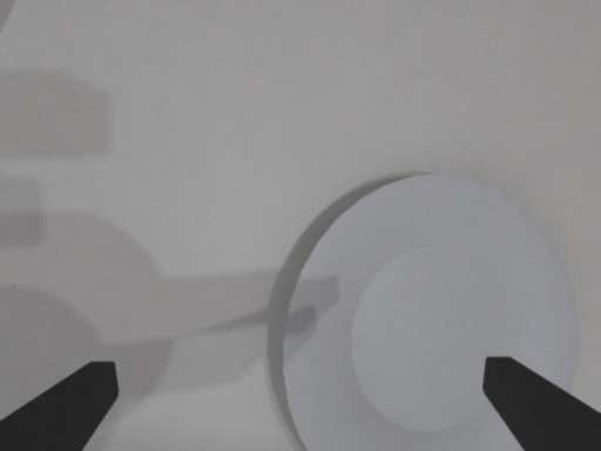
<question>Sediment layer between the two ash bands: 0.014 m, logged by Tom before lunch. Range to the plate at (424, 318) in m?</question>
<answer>Roughly 0.198 m</answer>
